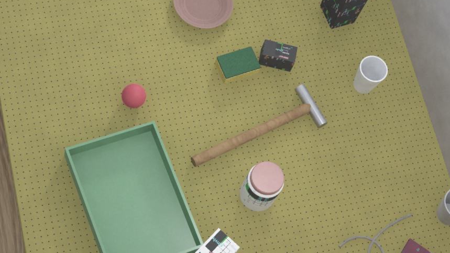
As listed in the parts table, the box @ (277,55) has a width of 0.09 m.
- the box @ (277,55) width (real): 0.09 m
